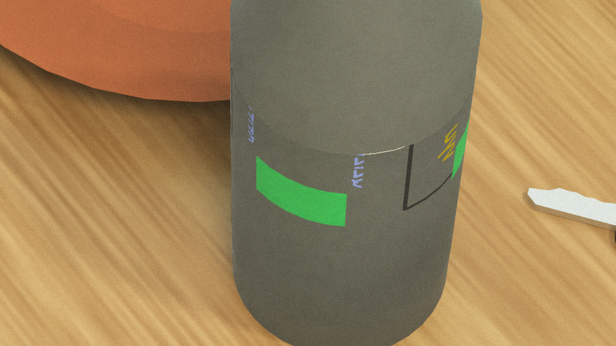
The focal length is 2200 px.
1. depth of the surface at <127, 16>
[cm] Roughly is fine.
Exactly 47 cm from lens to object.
47 cm
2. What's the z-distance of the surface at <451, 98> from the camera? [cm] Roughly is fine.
37 cm
